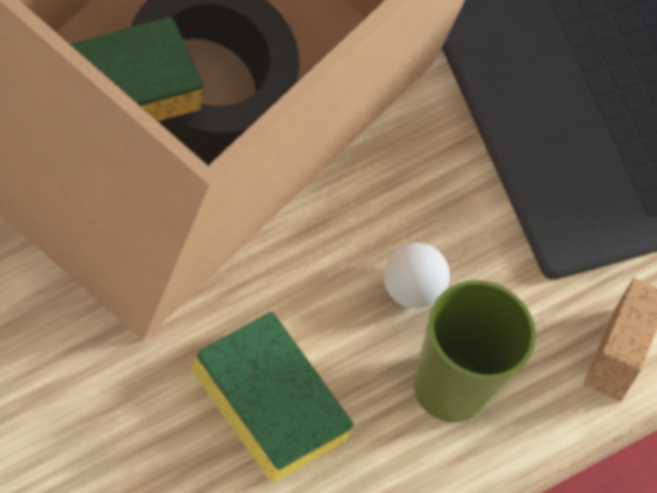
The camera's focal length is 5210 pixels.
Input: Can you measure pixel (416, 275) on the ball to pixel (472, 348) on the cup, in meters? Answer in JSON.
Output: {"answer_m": 0.06}
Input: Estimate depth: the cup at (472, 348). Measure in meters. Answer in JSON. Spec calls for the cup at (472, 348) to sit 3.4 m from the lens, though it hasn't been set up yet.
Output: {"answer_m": 3.39}
